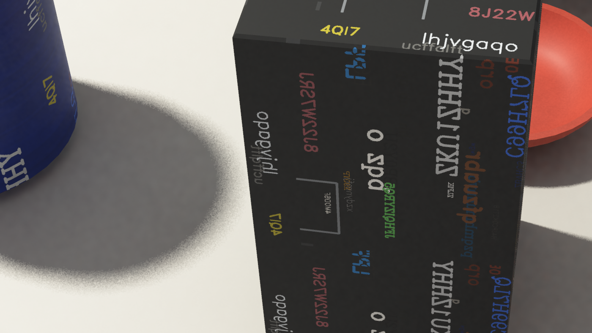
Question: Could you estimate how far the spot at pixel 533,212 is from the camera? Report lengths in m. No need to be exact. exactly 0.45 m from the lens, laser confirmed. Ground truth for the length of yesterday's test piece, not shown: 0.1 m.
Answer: 0.45 m

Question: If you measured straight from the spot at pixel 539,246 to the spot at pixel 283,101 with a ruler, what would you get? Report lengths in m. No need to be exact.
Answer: 0.14 m

